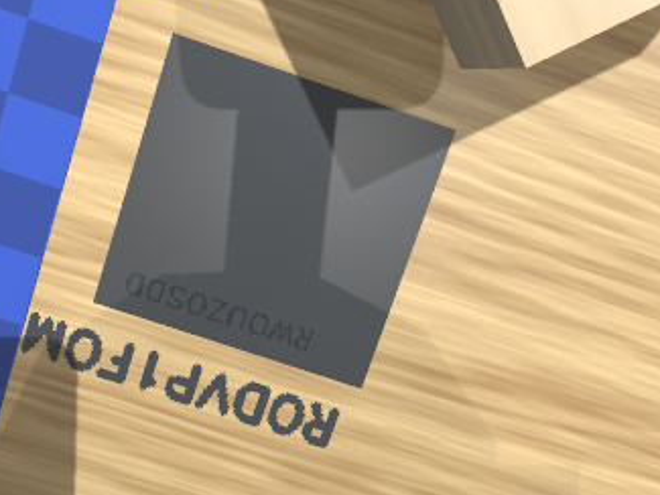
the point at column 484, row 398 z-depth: 15.9 centimeters
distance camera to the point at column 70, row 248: 15.3 centimeters
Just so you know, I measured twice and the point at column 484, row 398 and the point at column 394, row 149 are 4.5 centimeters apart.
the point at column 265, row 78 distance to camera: 14.8 centimeters
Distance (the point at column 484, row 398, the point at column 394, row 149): 4.5 centimeters
